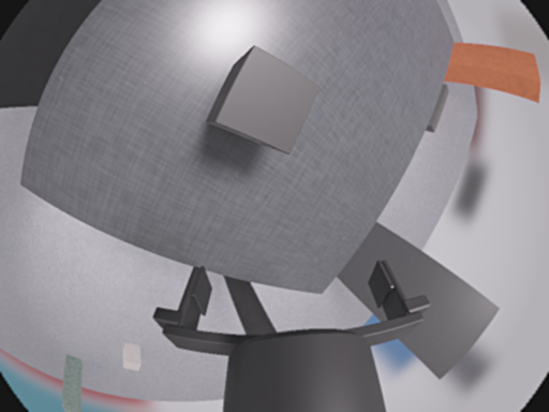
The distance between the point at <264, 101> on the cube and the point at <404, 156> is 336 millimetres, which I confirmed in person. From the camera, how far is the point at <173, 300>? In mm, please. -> 1243 millimetres
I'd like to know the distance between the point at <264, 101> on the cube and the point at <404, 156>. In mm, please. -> 336 millimetres
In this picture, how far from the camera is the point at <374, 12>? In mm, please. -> 177 millimetres
